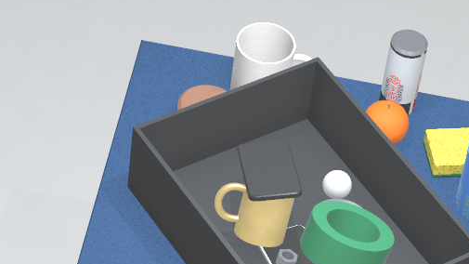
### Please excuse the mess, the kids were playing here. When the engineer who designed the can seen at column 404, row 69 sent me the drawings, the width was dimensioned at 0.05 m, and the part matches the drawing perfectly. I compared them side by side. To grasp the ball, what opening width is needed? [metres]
0.04

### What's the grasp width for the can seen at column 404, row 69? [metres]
0.05

